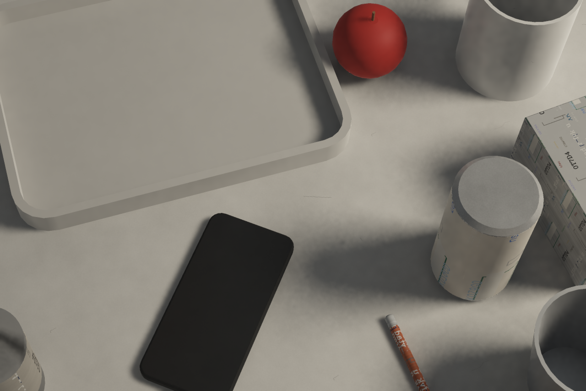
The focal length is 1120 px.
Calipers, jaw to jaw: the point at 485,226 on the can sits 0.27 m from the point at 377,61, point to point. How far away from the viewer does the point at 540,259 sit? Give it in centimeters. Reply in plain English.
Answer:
The camera is 110.7 cm from the point at 540,259.
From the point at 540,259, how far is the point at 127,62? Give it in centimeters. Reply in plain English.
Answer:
48.1 cm
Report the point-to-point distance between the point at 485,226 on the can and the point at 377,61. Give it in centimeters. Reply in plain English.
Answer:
From what you told me, 27 cm.
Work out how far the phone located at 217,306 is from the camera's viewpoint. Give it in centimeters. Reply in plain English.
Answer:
It's 106.3 cm away.
